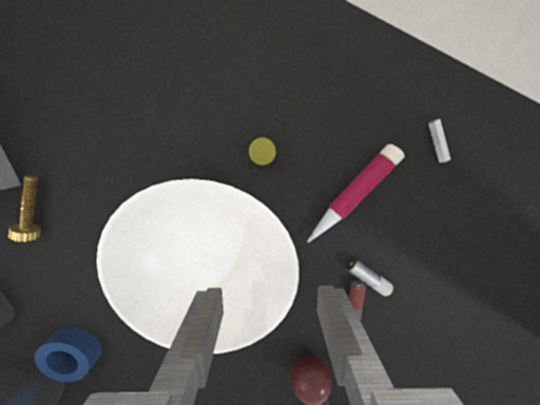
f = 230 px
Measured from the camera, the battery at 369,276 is 21.8 cm away.
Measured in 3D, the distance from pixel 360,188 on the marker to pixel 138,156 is 19.1 cm.
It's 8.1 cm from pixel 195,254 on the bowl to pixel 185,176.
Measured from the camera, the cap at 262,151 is 19.5 cm away.
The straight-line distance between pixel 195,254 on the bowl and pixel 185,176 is 8.1 cm.
